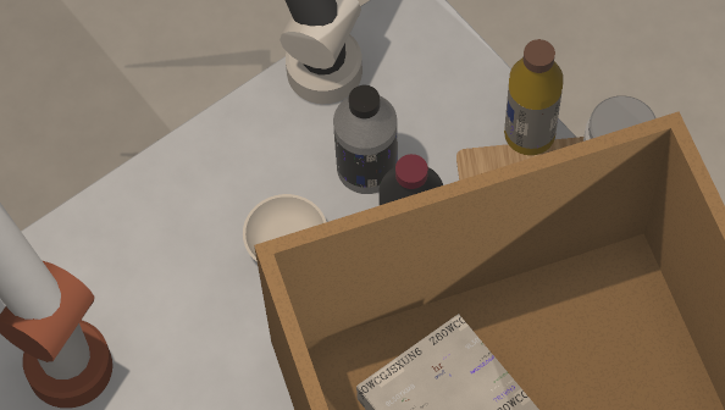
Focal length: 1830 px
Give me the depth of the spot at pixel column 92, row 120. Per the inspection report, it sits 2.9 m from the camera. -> 2.9 m.
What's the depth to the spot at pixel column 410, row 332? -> Around 1.78 m.
